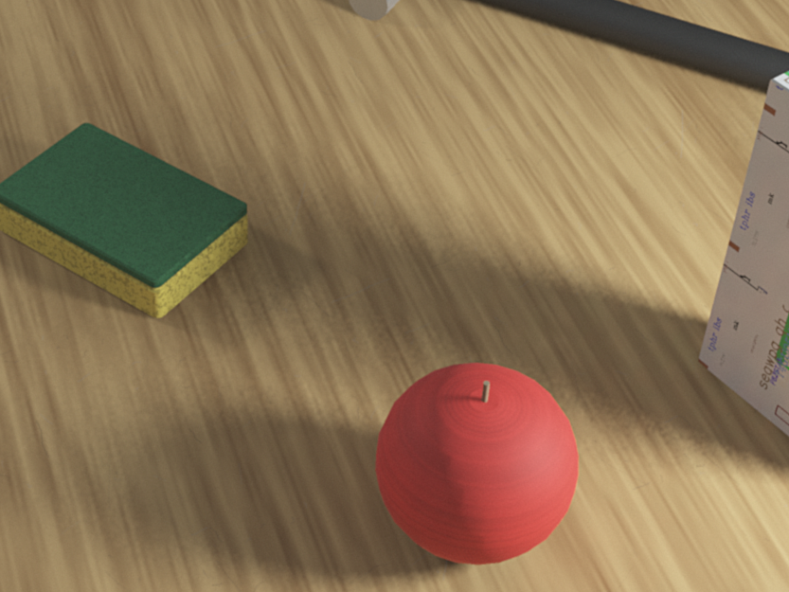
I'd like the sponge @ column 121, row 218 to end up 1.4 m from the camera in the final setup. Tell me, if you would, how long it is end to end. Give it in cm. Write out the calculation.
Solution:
Distance from the camera ≈ 81.7 cm
Edge pixels: (29, 163), (216, 269)
Span in pixels = √((216 − 29)² + (269 − 163)²) = 215 px
Focal length ≈ 1610 px
Actual span = distance from the camera × span in pixels ÷ focal length = 81.7 × 215 ÷ 1610 = 10.9 cm
